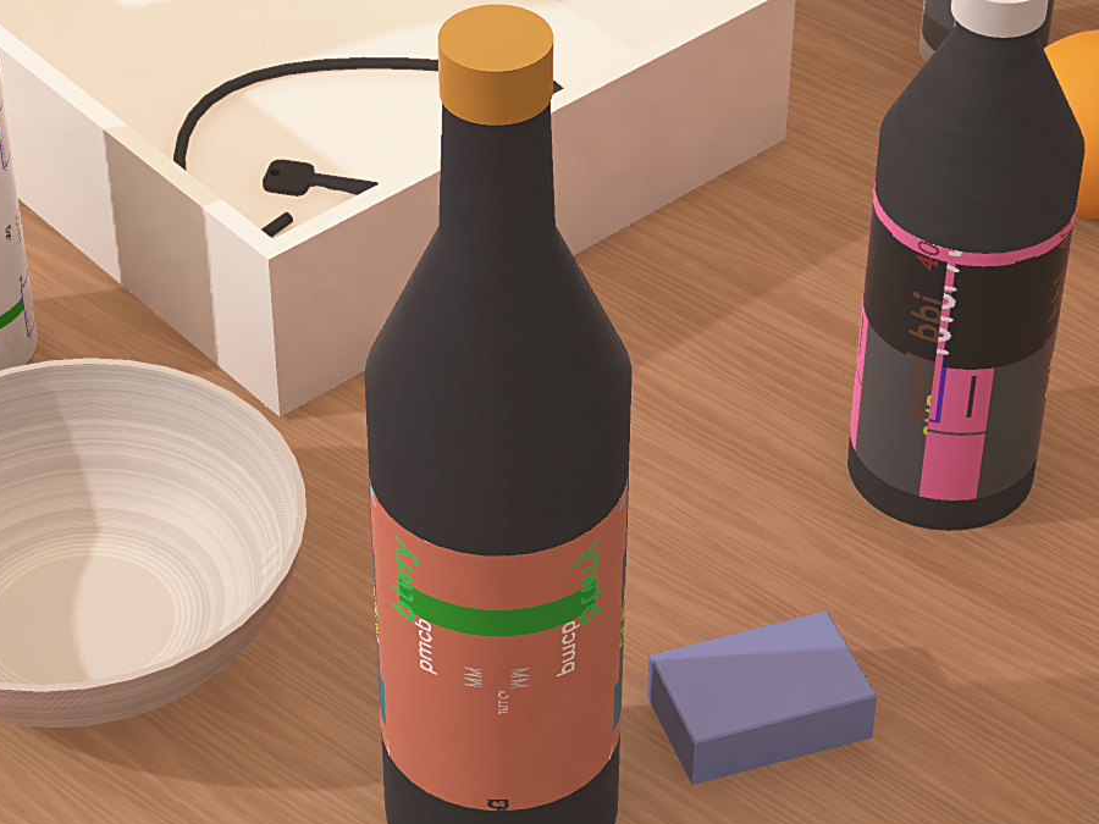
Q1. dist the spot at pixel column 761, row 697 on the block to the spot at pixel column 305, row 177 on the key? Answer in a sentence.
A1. Measured point to point, the spot at pixel column 761, row 697 on the block and the spot at pixel column 305, row 177 on the key are 33.8 centimeters apart.

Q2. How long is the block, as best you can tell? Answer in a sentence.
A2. The longest visible dimension of the block is 6.8 centimeters.

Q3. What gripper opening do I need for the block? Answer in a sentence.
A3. The block has a width of 4.6 centimeters.

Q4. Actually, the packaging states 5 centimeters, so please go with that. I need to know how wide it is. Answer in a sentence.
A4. For the block, the width is 5 centimeters.

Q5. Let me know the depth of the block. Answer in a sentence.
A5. The depth of the block is 109.4 centimeters.

